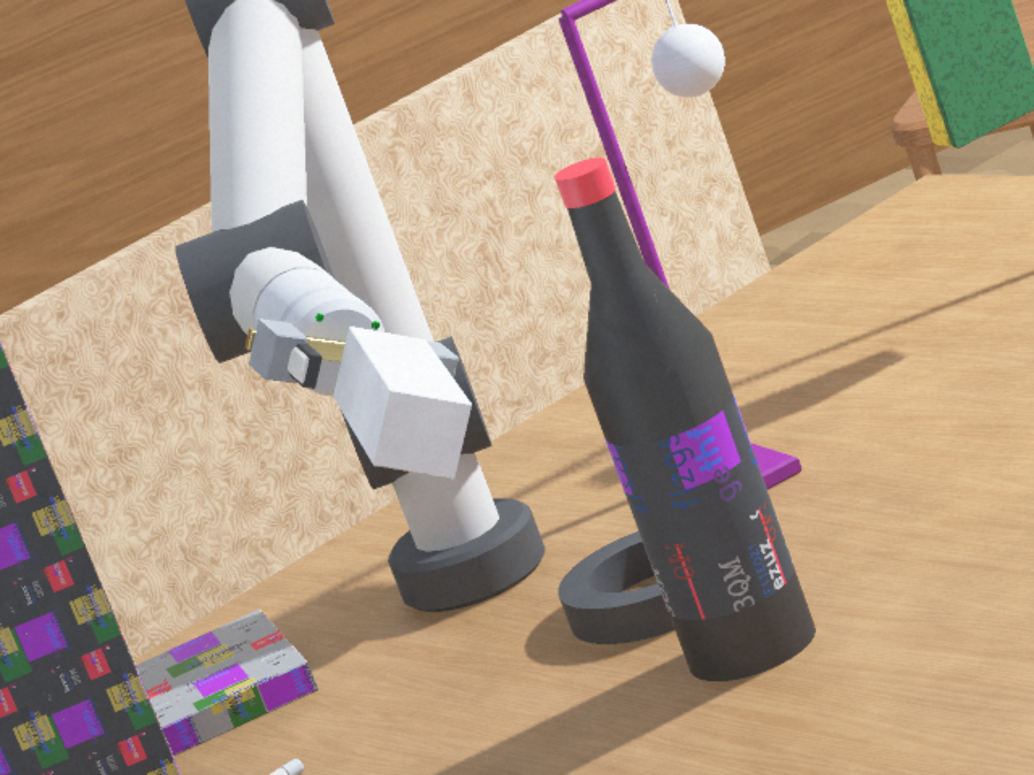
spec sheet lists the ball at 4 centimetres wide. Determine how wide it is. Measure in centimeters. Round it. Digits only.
4
